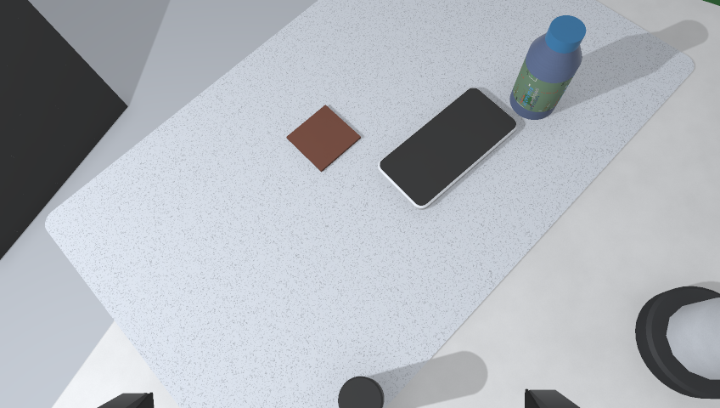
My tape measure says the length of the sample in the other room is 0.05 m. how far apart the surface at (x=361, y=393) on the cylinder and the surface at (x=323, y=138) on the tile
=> 0.261 m
